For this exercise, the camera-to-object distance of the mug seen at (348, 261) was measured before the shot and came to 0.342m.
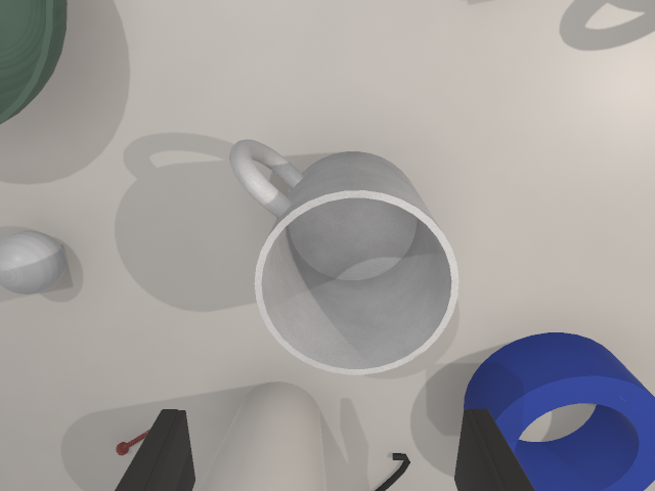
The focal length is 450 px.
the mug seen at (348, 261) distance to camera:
0.342m
